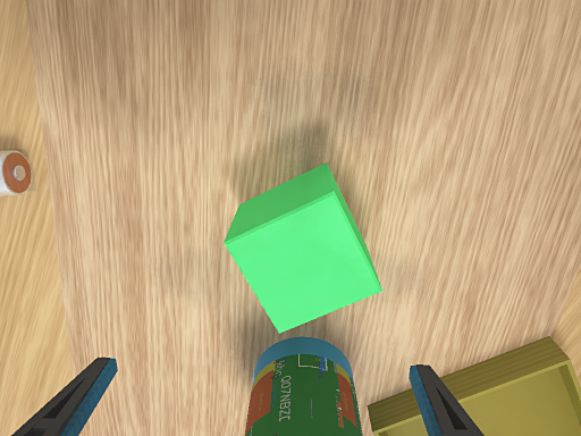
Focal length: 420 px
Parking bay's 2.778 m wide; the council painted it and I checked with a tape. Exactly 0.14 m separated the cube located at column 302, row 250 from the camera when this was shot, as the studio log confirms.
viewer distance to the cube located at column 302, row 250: 0.14 m
